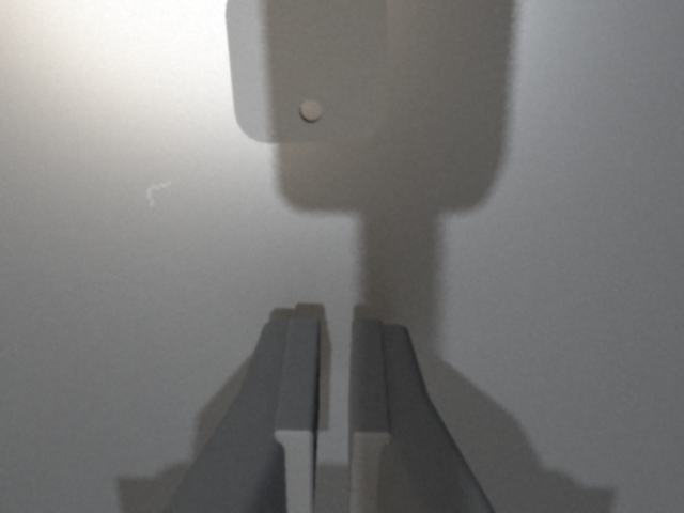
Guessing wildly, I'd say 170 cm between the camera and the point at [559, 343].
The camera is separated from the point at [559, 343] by 12.5 cm.
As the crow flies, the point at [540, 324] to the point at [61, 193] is 10.1 cm.
